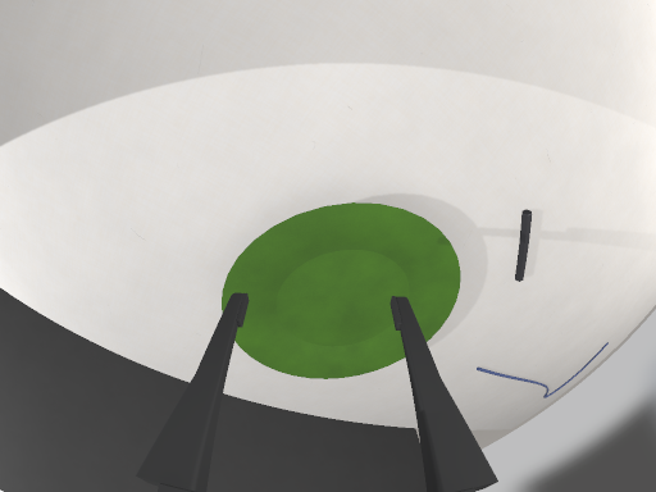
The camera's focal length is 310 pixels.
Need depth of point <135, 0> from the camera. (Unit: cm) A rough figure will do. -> about 10 centimeters
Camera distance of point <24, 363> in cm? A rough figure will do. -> about 34 centimeters
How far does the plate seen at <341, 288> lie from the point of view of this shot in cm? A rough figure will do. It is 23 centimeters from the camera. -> 23 centimeters
